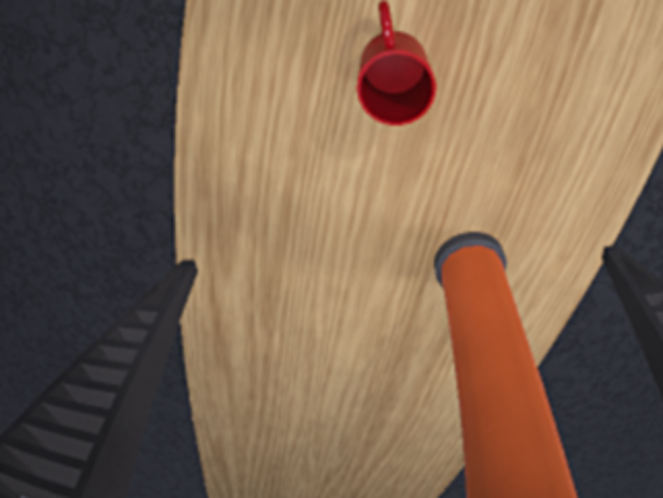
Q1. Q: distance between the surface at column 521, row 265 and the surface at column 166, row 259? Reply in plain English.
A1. Around 161 cm, point to point.

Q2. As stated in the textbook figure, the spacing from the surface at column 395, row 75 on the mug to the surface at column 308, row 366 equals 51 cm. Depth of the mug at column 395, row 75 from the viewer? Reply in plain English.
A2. The camera is 47 cm from the mug at column 395, row 75.

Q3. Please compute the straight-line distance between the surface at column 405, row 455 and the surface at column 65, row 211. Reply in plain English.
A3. Straight line: 182 cm.

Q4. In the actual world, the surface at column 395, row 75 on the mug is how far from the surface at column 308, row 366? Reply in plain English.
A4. It comes to 51 cm.

